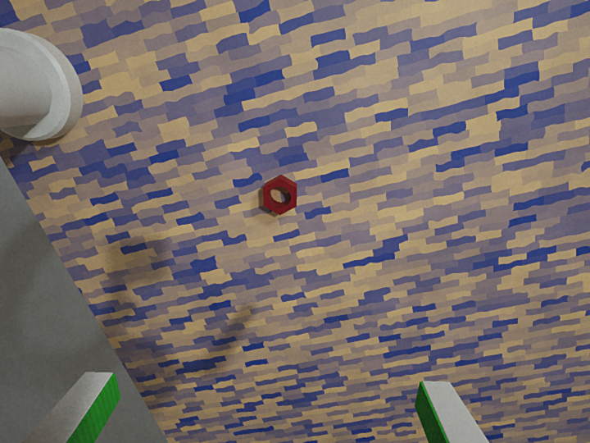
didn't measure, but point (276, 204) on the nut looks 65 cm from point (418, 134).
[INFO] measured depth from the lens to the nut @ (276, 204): 31.7 cm
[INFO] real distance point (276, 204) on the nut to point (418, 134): 14.9 cm
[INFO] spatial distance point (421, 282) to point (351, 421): 23 cm
